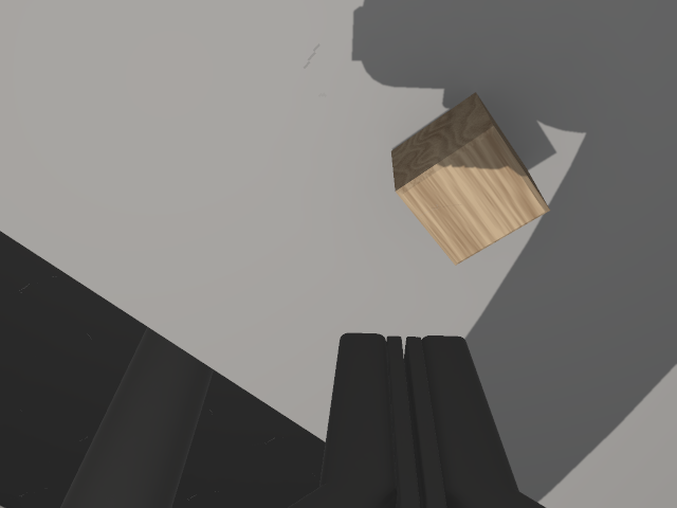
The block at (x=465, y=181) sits 14.6 centimetres from the camera.
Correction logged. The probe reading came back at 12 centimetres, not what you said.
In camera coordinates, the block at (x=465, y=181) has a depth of 12 centimetres.
